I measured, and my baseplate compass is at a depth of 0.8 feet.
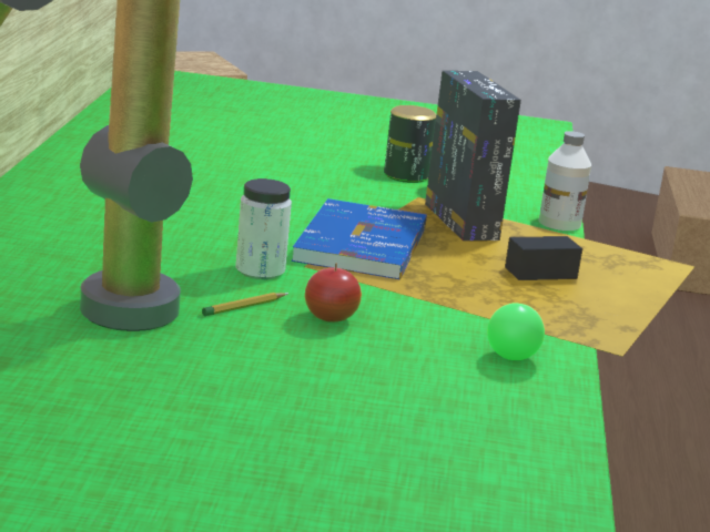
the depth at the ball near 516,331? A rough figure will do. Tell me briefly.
Along the camera's viewing axis, the ball near 516,331 is 5 feet out.

